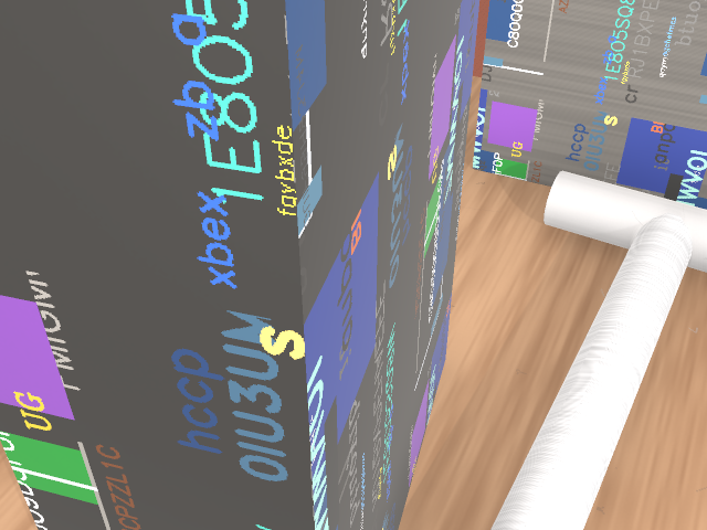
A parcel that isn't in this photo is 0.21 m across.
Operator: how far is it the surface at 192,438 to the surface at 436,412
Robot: 0.184 m
